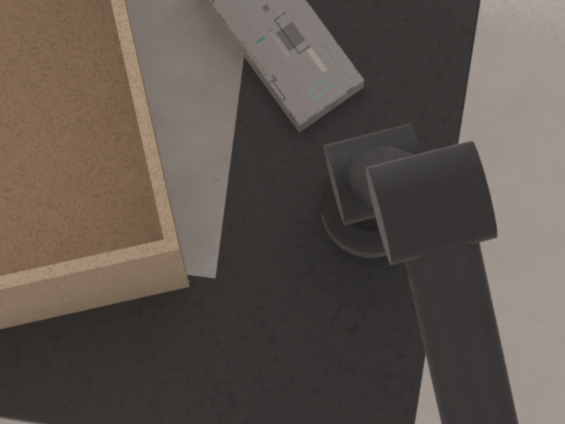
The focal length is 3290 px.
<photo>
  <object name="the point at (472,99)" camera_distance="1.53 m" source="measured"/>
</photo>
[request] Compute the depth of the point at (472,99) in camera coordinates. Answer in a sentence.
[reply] The depth is 1.53 m.
